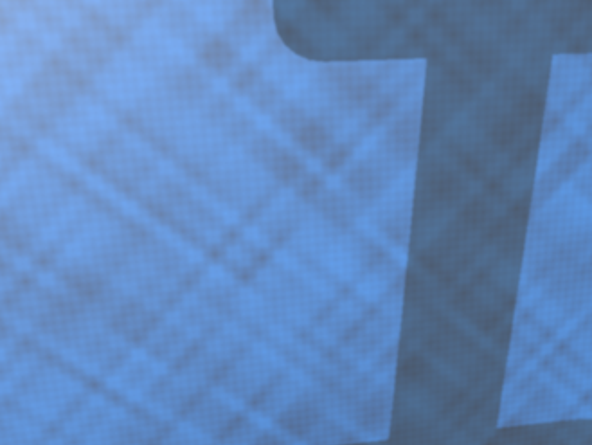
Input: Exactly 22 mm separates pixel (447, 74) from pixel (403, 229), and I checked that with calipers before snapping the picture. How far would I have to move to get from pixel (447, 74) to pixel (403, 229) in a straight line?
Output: 22 mm.
